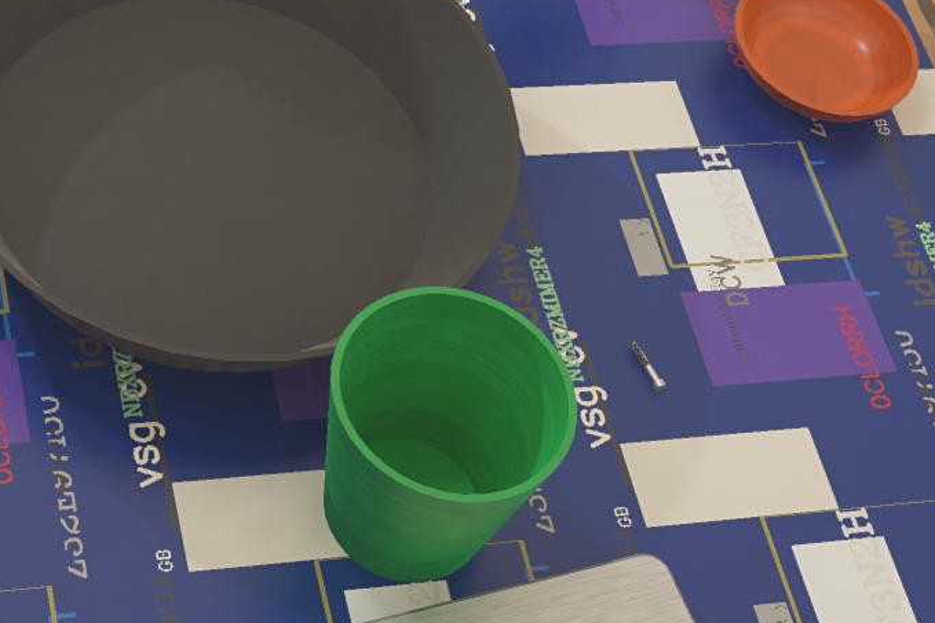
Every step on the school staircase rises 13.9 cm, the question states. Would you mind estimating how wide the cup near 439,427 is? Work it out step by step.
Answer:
Distance ≈ 80.9 cm
Edges: (327, 428), (571, 443)
Span in pixels = √((571 - 327)² + (443 - 428)²) = 244 px
Focal length ≈ 2350 px
True span = distance · span in pixels / focal length = 80.9 · 244 / 2350 = 8.4 cm
